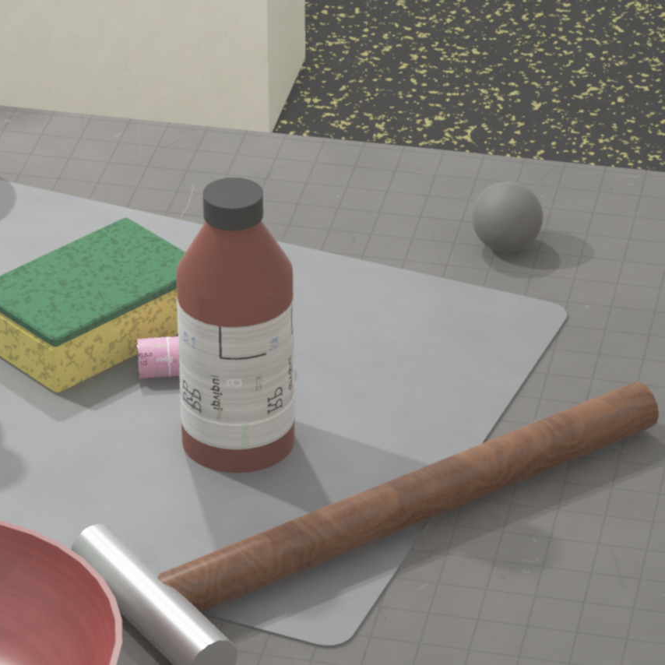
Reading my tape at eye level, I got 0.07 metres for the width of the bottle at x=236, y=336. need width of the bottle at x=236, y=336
0.07 metres, going by the figure you gave.

